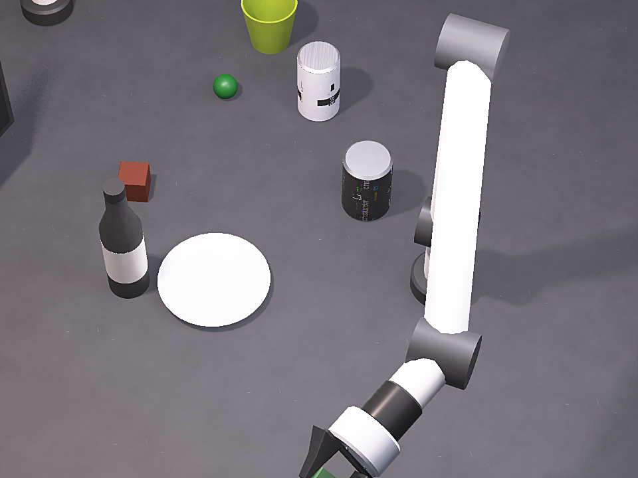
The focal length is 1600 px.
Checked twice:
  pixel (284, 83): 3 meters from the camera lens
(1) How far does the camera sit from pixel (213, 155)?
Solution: 2.9 meters
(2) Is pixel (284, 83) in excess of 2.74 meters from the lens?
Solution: Yes
